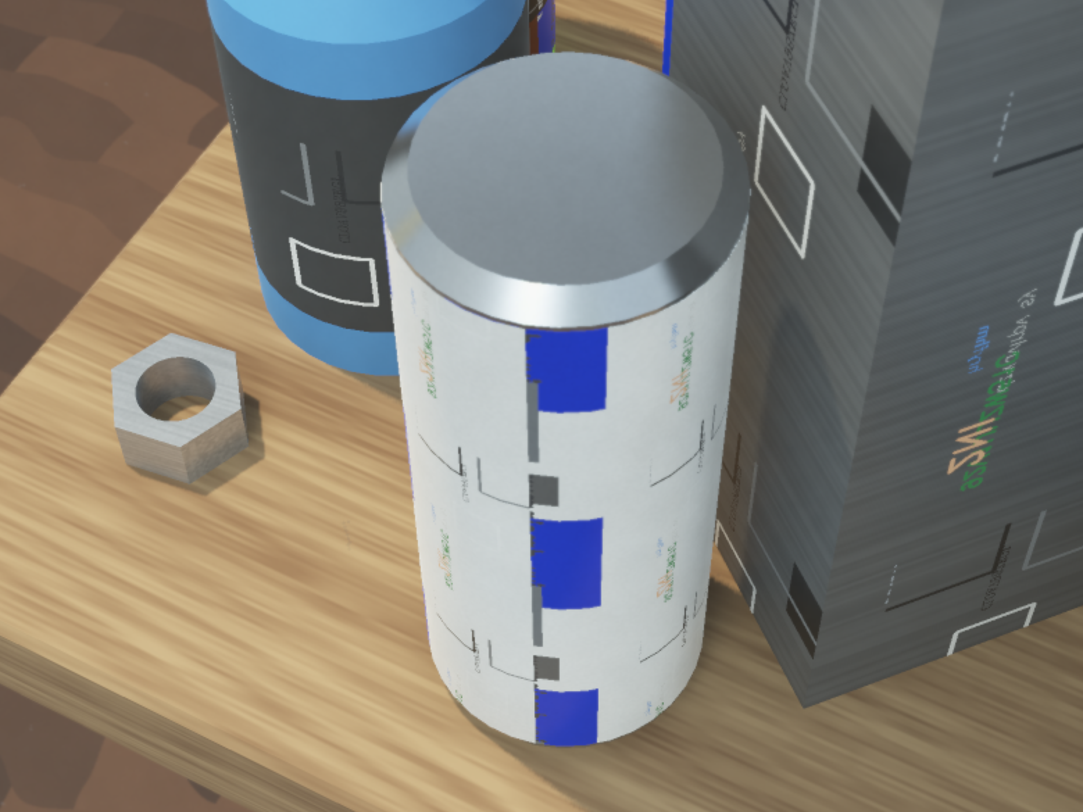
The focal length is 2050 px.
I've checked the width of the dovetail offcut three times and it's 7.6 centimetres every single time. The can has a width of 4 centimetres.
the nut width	2 centimetres
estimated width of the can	4 centimetres
